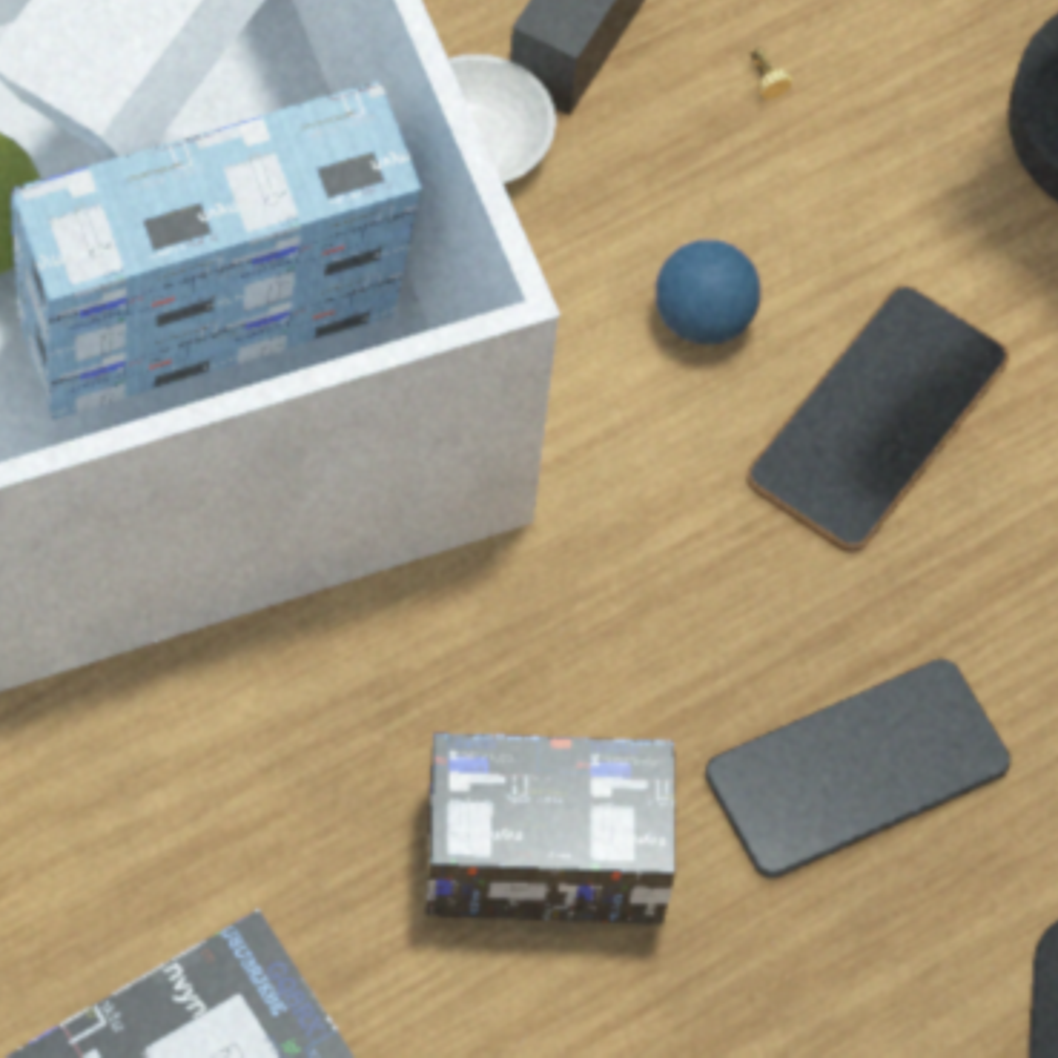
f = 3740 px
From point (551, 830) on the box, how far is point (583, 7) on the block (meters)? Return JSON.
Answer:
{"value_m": 0.49}
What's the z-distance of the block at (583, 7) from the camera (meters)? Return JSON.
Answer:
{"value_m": 2.04}
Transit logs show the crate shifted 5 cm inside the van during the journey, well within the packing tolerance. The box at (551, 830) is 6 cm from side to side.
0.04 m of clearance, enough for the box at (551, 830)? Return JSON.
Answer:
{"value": false}
